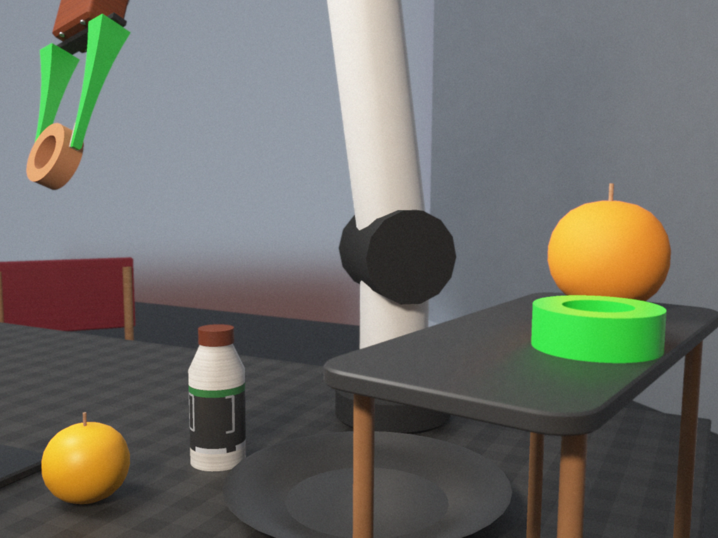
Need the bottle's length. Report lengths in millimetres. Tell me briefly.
124 mm or so.
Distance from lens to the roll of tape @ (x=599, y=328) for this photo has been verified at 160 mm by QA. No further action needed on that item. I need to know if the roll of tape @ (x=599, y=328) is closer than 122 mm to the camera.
No
